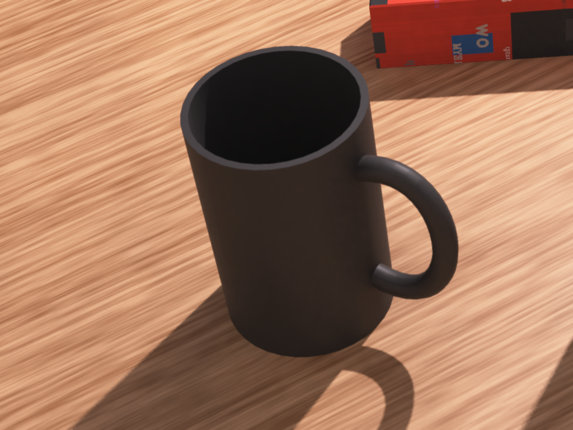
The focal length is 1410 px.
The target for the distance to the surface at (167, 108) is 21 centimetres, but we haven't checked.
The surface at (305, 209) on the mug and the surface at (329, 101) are 6 centimetres apart.
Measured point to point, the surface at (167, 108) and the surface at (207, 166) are 19 centimetres apart.
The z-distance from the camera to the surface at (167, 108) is 70 centimetres.
